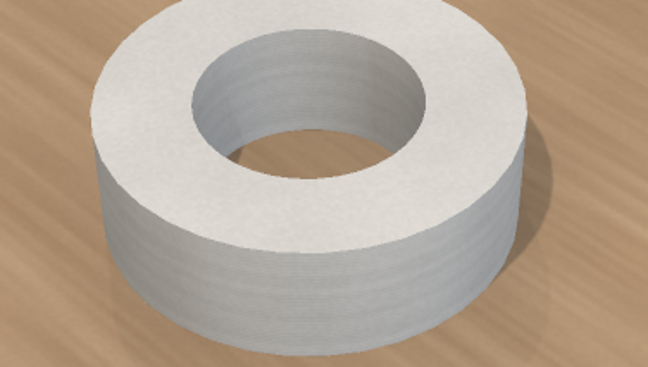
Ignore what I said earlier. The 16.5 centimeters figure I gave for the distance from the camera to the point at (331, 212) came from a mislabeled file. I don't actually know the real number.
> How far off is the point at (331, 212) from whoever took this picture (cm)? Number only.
22.4
